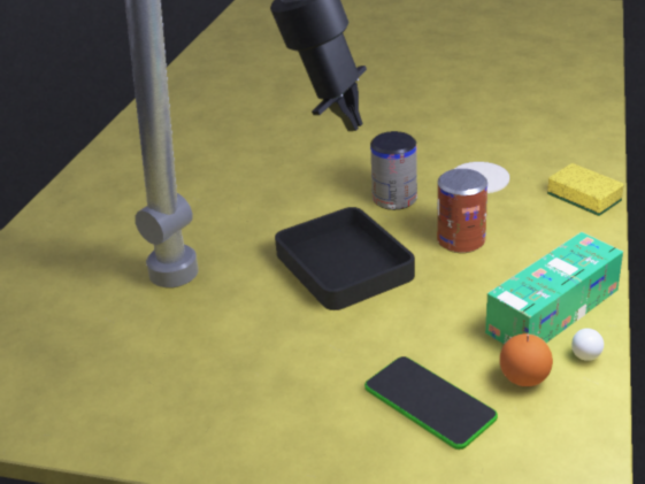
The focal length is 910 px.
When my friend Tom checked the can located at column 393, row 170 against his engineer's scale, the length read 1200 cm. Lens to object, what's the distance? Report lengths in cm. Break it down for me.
1200 cm can't be right, so I'll go by the picture.
Actual span: about 12.6 cm
Edges: (393, 131), (393, 209)
Apparent span = 209 - 131 = 78 px
Depth = focal length * actual span / apparent span = 910 * 12.6 / 78 = 147.0 cm
